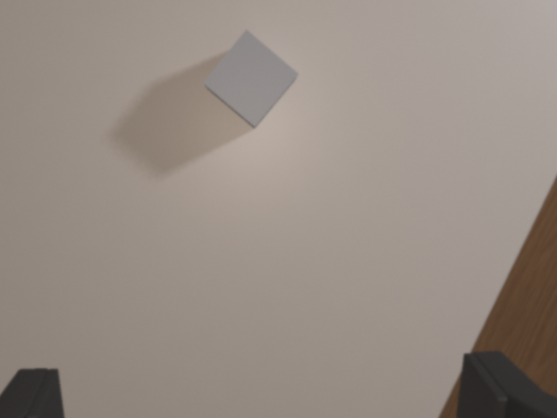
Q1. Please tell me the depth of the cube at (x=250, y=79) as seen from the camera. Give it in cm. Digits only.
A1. 39.3

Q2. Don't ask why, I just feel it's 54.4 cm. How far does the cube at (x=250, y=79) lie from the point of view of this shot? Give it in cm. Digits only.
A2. 39.3

